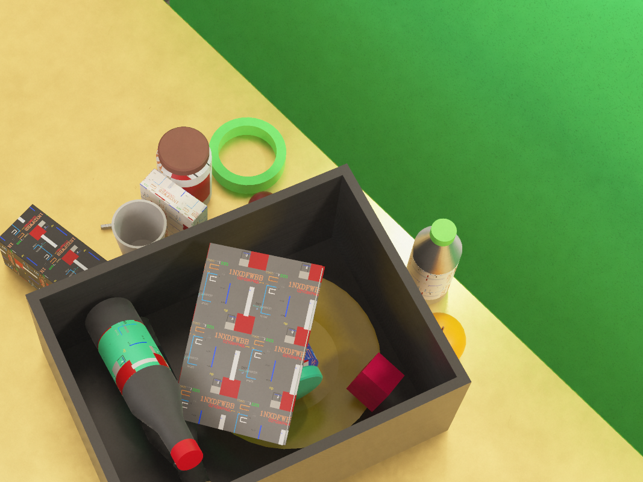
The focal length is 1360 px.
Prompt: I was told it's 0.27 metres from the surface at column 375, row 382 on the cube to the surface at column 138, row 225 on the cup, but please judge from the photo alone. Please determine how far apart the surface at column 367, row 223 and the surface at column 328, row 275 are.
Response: 0.16 metres

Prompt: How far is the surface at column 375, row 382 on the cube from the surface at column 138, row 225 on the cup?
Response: 0.36 metres

